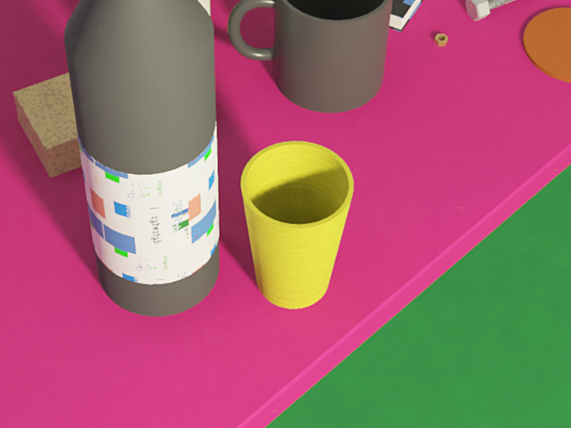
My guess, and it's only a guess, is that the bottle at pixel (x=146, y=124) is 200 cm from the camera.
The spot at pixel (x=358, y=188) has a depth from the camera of 101 cm.
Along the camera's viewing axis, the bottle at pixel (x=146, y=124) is 78 cm out.
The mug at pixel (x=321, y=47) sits 101 cm from the camera.
